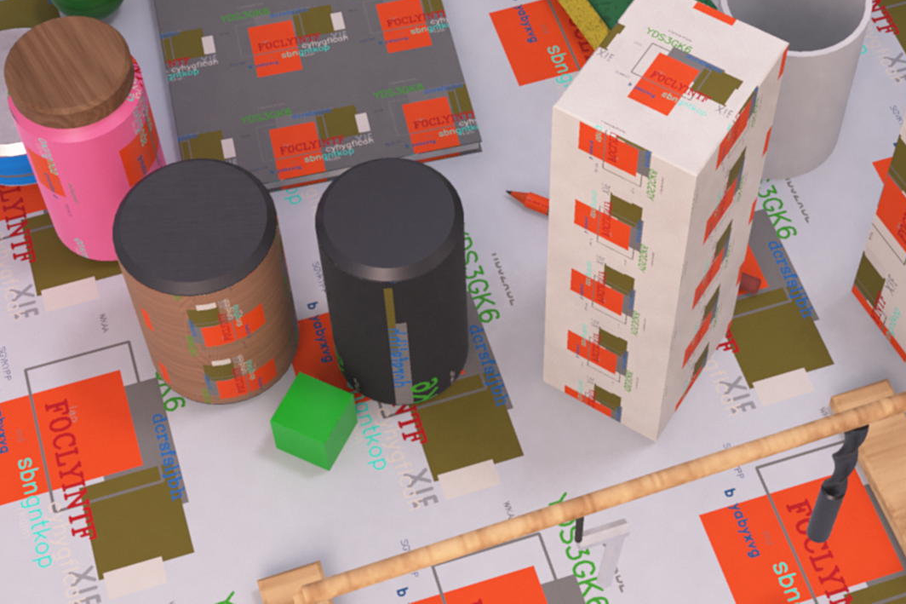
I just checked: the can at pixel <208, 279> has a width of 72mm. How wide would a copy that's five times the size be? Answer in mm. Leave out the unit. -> 360
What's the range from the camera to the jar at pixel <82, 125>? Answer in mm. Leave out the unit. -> 825
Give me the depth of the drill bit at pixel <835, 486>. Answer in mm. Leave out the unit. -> 733
